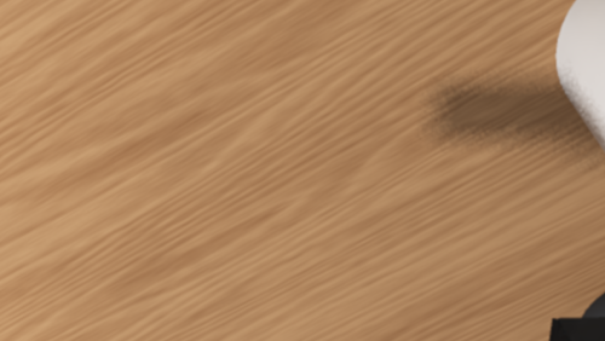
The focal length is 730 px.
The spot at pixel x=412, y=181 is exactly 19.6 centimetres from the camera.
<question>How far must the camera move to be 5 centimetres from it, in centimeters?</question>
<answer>14.6 centimetres</answer>
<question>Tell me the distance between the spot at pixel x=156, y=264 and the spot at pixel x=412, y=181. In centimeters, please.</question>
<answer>about 7.4 centimetres</answer>
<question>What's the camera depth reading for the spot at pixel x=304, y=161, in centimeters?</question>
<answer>about 19.2 centimetres</answer>
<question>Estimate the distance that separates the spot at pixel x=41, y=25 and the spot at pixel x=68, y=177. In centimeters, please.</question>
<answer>about 4 centimetres</answer>
